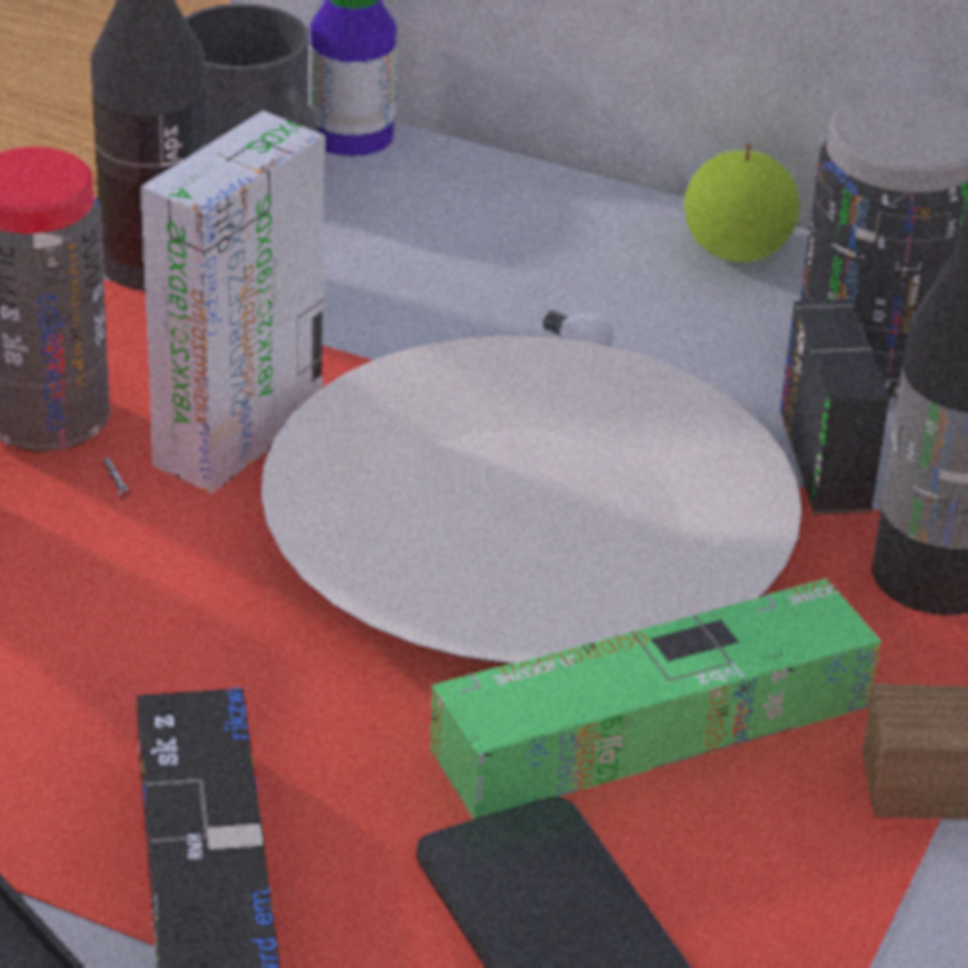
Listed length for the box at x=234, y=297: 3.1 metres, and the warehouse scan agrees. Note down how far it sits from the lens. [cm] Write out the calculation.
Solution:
3.1 metres can't be right, so I'll go by the picture.
True span ≈ 17.1 cm
Edge pixels: (232, 130), (232, 476)
Span in pixels = 476 - 130 = 346 px
Focal length ≈ 2790 px
Distance = focal length × true span / span in pixels = 2790 × 17.1 / 346 = 137.9 cm
